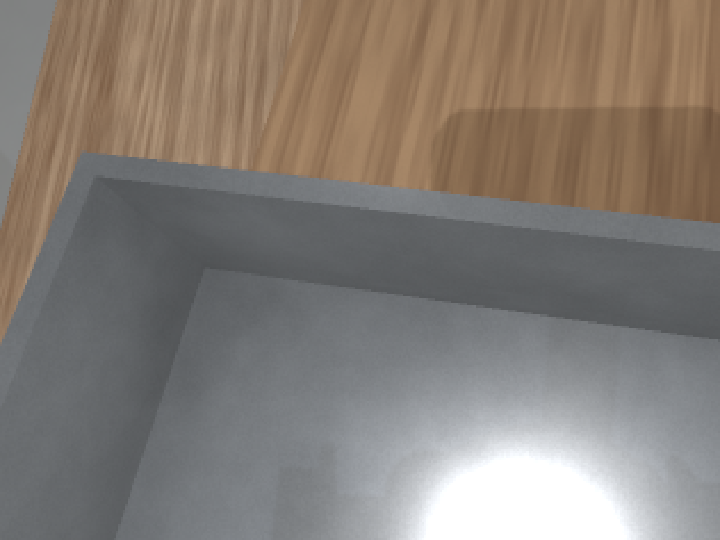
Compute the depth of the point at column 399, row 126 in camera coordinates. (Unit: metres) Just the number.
0.24
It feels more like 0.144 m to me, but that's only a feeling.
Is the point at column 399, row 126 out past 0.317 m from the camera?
No.
